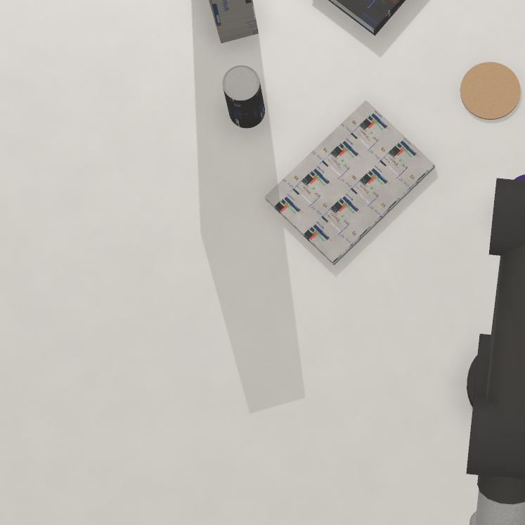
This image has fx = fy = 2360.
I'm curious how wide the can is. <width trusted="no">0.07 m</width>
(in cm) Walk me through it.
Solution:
Distance ≈ 336.2 cm
Edges: (226, 100), (261, 92)
Size in the image = √((261 − 226)² + (100 − 92)²) = 36 px
Real size = distance × size in the image ÷ focal length = 336.2 × 36 ÷ 2360 = 5.1 cm
